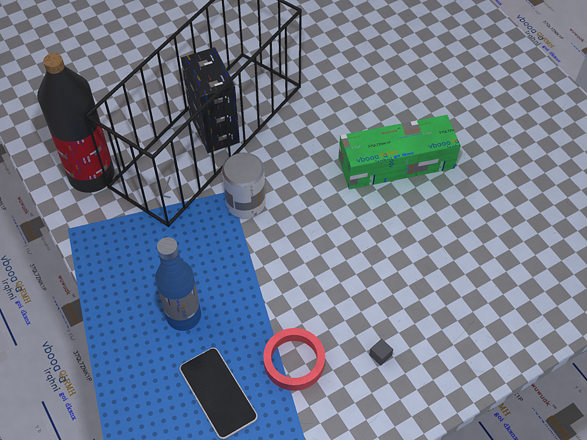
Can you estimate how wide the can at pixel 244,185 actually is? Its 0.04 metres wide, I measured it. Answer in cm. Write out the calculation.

Real size ≈ 4.0 cm, as given
No estimate is needed, so the answer is 4.0 cm.
